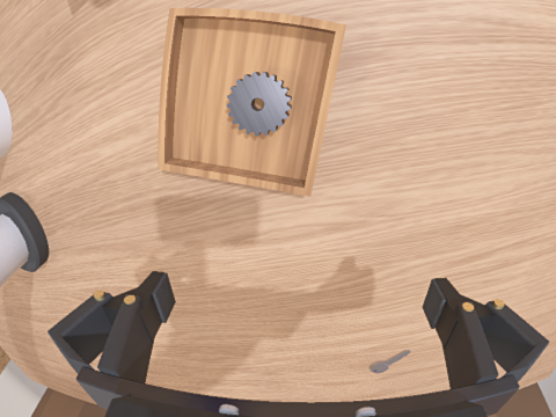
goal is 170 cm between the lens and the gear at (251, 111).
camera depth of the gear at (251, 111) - 15.9 cm.
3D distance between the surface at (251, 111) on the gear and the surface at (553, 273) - 29.7 cm.
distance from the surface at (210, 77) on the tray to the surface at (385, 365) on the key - 29.3 cm.
